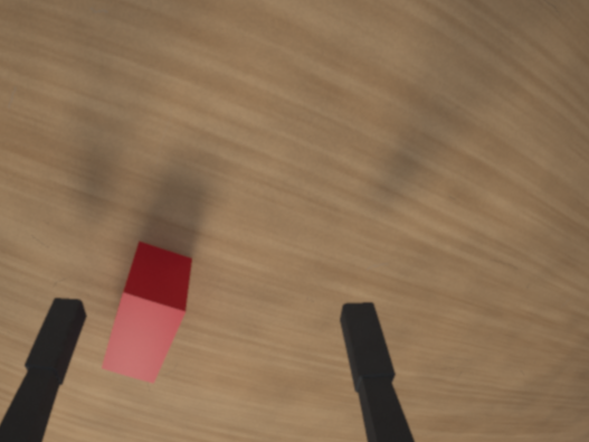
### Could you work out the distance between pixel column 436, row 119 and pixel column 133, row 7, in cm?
8.4

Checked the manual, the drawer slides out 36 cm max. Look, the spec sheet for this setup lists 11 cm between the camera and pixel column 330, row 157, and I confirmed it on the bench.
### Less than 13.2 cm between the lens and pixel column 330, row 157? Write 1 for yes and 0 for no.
1

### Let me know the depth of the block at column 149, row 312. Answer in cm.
10.2

